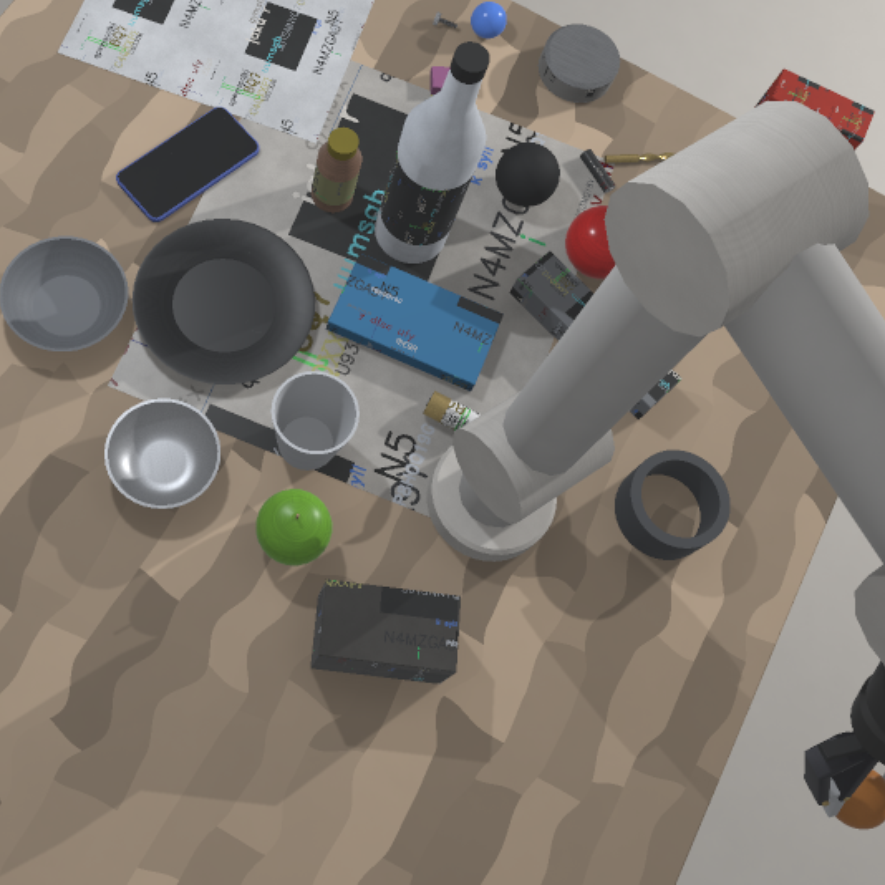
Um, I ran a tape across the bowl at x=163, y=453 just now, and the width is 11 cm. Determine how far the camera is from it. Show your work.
Real size ≈ 11.0 cm, as given
Opposite edges: (105, 453), (219, 453)
Size in the image = 219 − 105 = 114 px
Focal length ≈ 1240 px
Depth = focal length × real size / size in the image = 1240 × 11.0 / 114 = 119.6 cm
